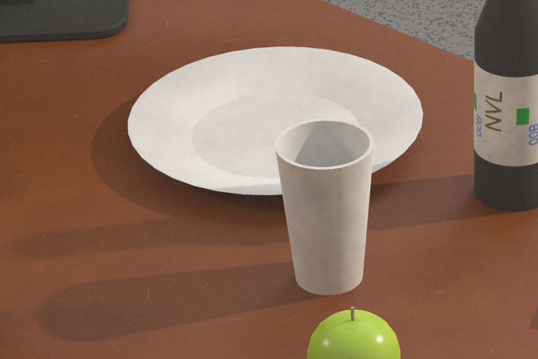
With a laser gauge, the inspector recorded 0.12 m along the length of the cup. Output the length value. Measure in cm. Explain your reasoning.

Actual size ≈ 12.0 cm (your figure)
So the length is 12.0 cm.
